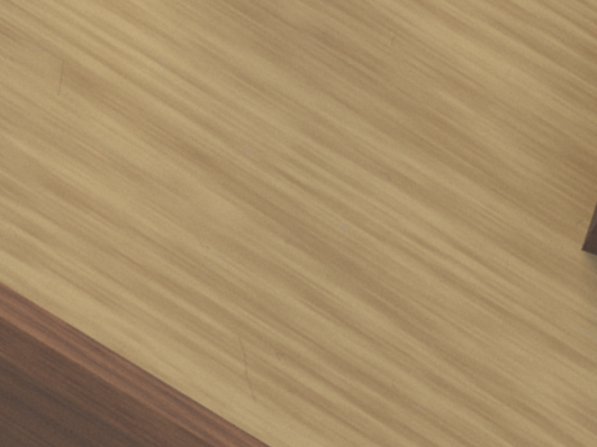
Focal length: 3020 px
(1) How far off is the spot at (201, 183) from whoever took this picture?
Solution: approx. 93.1cm
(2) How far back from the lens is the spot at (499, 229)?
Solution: approx. 93cm
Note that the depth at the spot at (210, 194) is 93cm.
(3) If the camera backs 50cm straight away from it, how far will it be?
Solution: 143cm
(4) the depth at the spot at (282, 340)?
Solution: approx. 92.1cm
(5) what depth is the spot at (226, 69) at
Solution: approx. 93.8cm
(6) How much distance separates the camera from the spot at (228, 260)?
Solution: approx. 92.6cm
